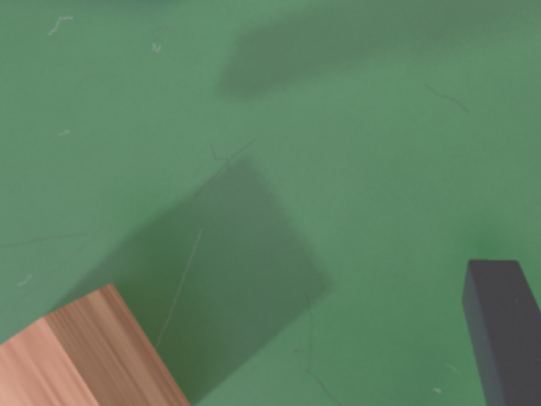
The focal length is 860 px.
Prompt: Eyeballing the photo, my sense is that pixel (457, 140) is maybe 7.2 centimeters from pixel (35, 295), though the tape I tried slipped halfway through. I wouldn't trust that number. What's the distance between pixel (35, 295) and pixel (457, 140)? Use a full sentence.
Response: A straight line from pixel (35, 295) to pixel (457, 140) would be 10 centimeters long.

